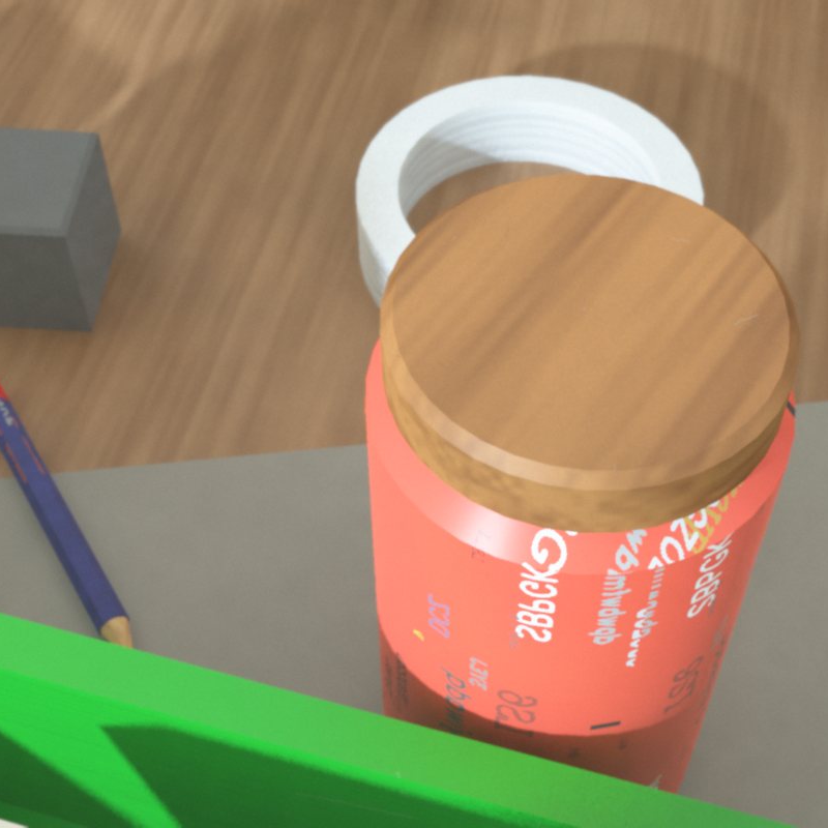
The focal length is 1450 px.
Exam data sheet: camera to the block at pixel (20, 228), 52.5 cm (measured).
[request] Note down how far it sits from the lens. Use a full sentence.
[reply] Measured from the camera, the block at pixel (20, 228) is 52.5 cm away.
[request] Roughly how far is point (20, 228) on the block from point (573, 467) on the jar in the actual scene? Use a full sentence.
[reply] The direct distance between point (20, 228) on the block and point (573, 467) on the jar works out to 31.2 cm.
